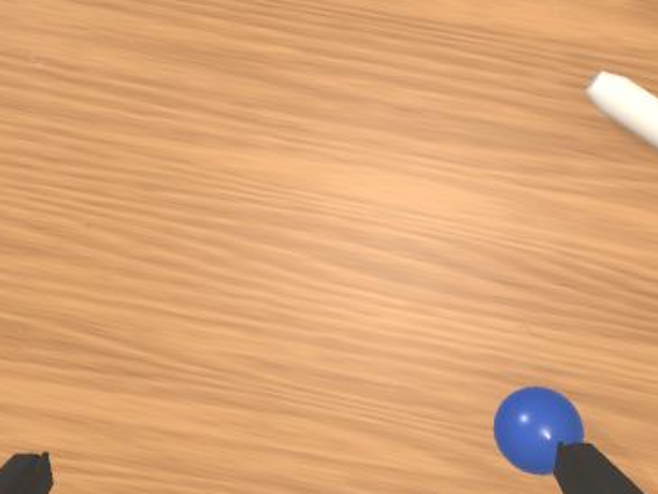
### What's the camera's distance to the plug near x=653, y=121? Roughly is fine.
22 centimeters

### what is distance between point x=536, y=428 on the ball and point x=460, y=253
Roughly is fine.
6 centimeters

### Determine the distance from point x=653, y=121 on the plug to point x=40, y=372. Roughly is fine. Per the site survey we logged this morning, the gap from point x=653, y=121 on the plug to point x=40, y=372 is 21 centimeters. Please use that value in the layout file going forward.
21 centimeters

